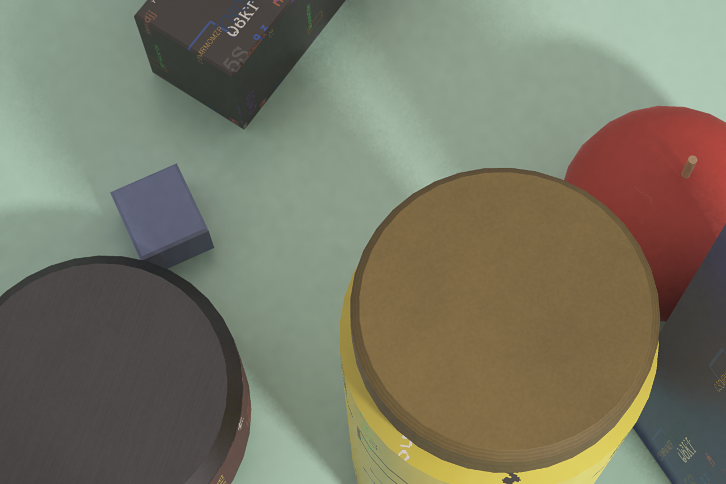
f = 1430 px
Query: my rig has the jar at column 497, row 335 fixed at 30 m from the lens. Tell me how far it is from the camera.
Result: It looks closer to 29.8 centimeters, so I'd double-check that 30 m.
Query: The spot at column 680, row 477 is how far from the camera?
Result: Approximately 41.8 centimeters.
